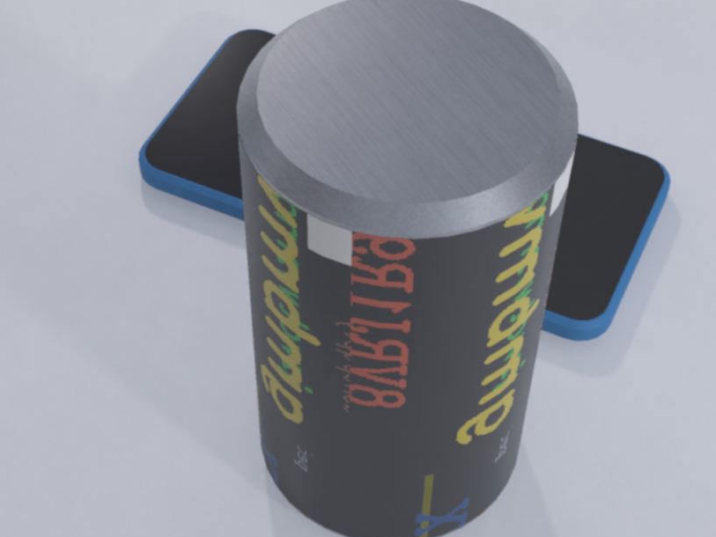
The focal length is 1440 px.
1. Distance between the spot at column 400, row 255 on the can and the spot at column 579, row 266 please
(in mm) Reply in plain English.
The distance is about 144 mm.
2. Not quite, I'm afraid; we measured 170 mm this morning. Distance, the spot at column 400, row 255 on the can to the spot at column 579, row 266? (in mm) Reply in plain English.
170 mm
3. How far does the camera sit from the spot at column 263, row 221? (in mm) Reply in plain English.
325 mm.
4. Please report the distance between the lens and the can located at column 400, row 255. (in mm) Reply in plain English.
The depth is 307 mm.
